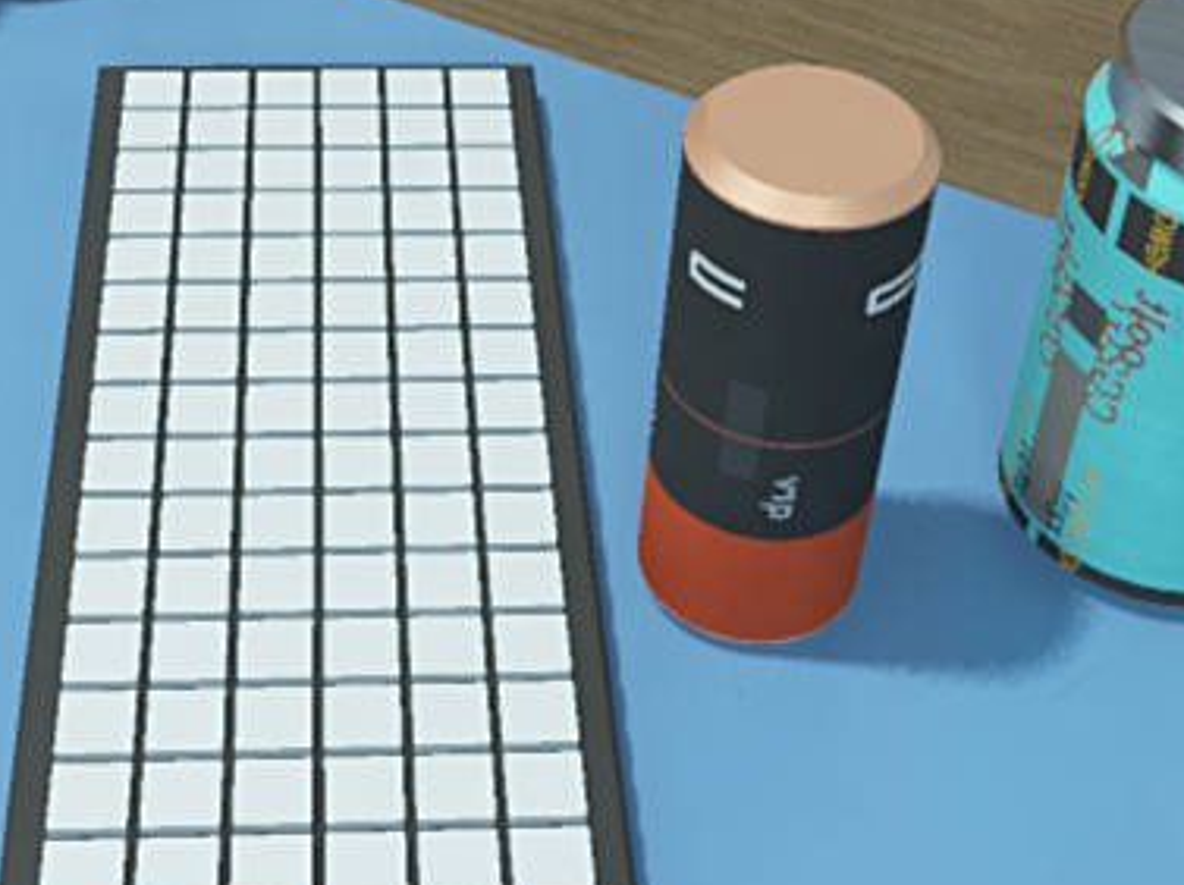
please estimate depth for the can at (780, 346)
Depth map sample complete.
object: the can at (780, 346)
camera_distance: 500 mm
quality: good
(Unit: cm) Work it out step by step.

Depth ≈ 50.0 cm, as given
There's nothing to calculate: the depth is 50.0 cm.
